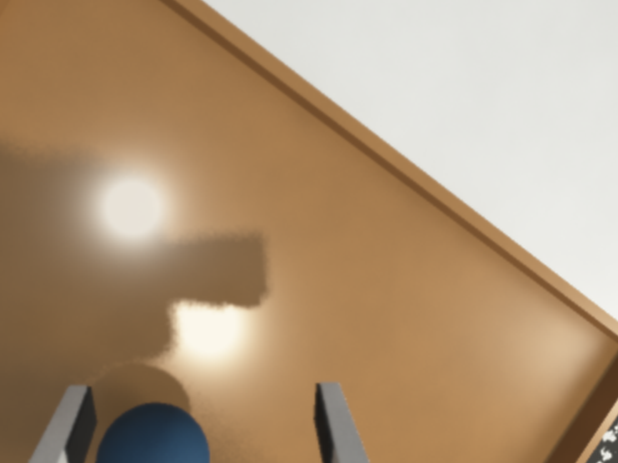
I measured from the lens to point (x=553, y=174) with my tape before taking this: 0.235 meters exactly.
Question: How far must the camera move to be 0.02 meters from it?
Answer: That comes to 0.215 meters.

